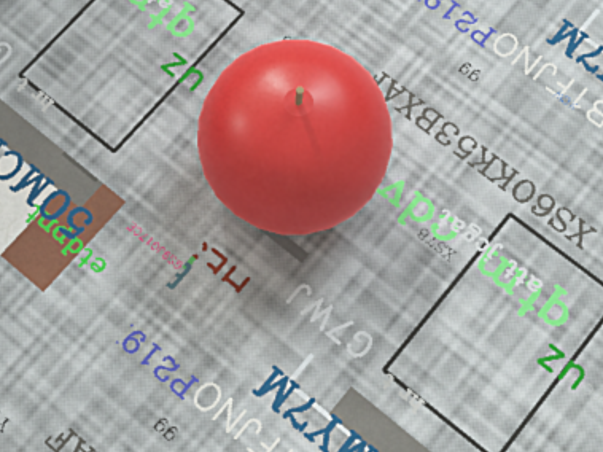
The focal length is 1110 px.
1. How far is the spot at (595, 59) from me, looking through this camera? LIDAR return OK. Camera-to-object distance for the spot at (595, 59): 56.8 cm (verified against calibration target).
56.8 cm
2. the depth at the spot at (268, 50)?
48.4 cm
